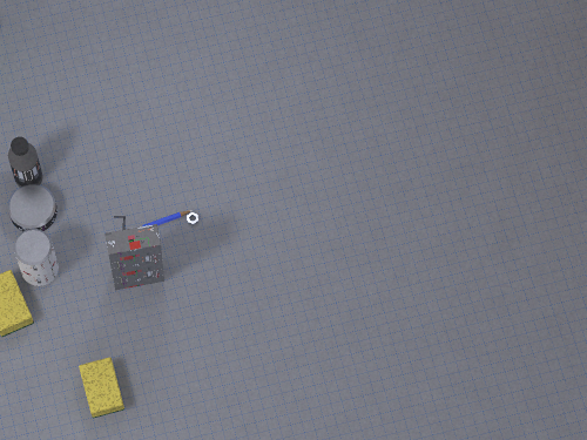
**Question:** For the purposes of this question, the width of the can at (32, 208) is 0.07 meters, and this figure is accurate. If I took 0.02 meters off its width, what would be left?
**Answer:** 0.05 meters

